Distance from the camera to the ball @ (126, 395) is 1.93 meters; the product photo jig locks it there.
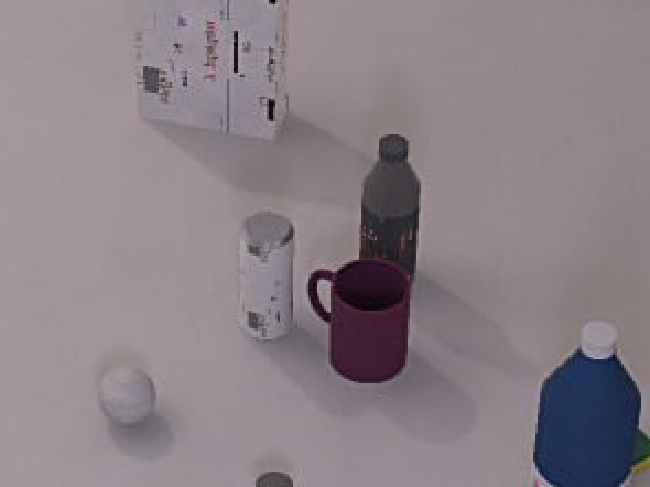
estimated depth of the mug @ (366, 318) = 1.95 meters
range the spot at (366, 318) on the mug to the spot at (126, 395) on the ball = 0.19 meters
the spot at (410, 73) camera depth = 2.27 meters
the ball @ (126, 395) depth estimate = 1.93 meters
